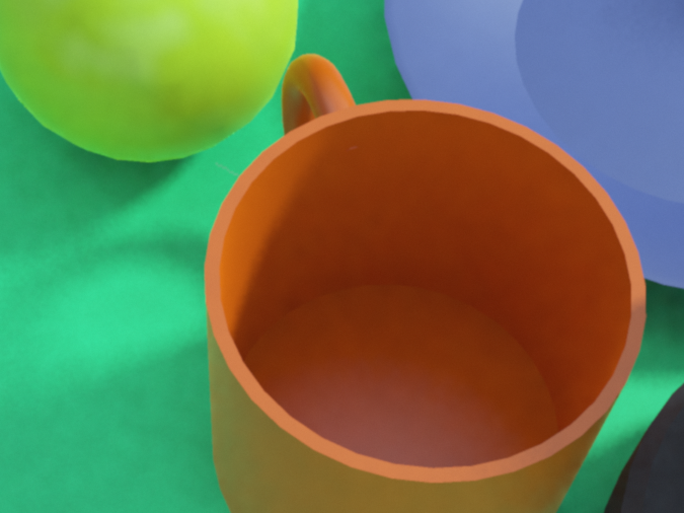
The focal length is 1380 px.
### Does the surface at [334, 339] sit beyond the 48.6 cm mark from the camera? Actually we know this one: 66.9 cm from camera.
Yes

